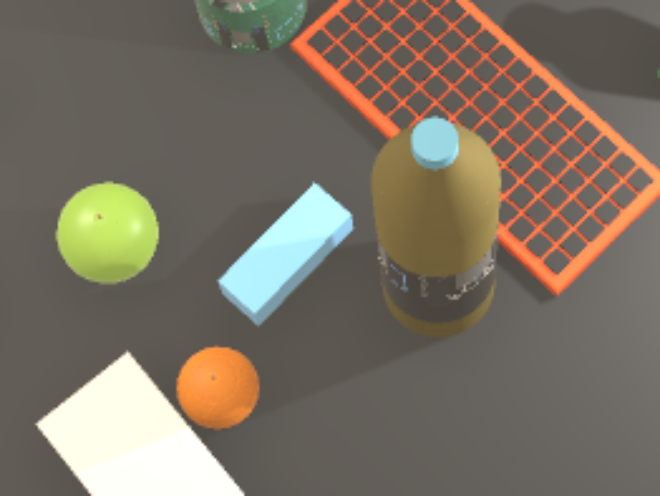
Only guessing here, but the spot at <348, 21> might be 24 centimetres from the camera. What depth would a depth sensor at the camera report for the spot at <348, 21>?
165 centimetres

